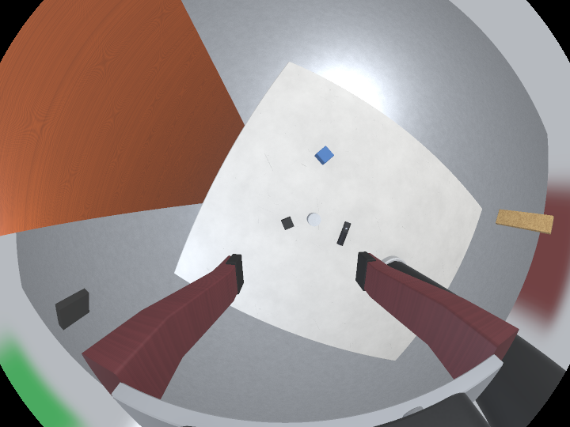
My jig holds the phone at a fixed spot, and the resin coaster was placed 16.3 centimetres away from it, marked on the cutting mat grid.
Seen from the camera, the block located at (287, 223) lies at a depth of 38.6 centimetres.
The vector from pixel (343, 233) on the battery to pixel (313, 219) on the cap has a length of 7.1 centimetres.
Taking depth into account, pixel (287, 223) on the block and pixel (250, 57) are 152.7 centimetres apart.
